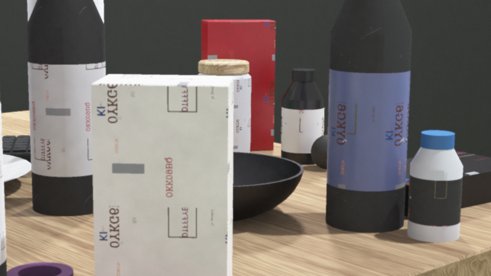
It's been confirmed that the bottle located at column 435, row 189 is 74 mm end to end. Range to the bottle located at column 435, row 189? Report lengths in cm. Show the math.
True size ≈ 7.4 cm (given)
Endpoints: (433, 242), (438, 131)
Size in pixels = sqrt((438 - 433)^2 + (242 - 131)^2) = 111 px
Focal length ≈ 930 px
Depth = focal length * true size / size in pixels = 930 * 7.4 / 111 = 62.0 cm
